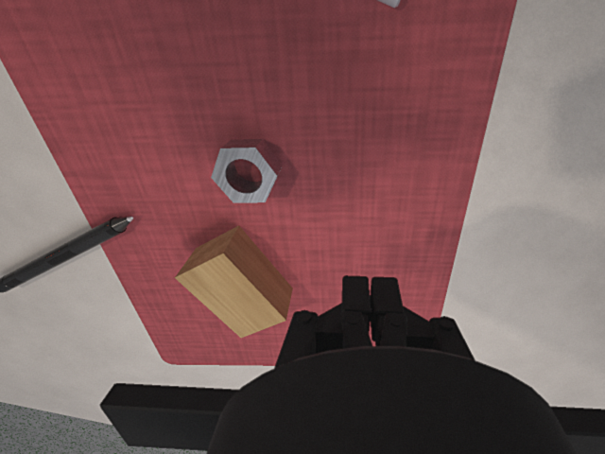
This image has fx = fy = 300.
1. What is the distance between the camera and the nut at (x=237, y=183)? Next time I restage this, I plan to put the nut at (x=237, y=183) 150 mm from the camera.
180 mm
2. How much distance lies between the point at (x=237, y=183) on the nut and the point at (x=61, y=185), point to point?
119 mm
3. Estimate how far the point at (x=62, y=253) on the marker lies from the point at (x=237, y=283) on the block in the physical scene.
128 mm
